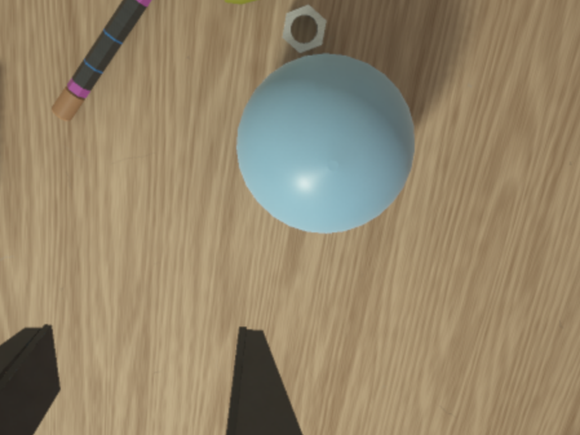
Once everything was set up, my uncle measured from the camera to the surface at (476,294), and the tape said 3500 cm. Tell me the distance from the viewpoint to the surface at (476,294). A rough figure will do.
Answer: 3500 cm can't be right. It looks like about 27 cm.
